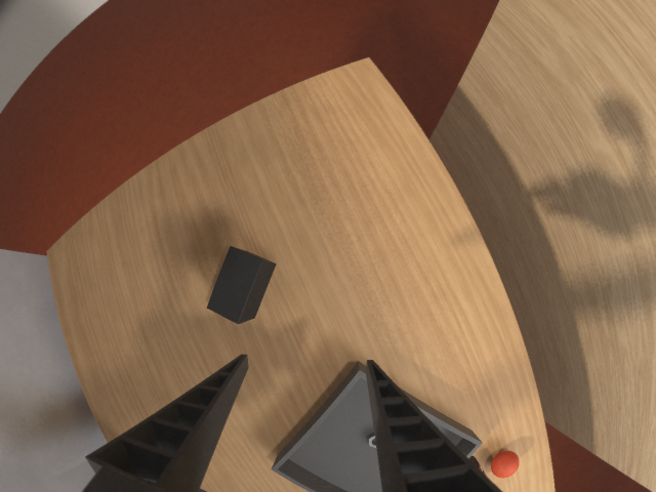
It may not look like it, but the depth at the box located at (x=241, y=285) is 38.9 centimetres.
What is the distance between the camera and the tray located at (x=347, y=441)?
41.8 centimetres
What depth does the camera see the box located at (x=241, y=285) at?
38.9 centimetres
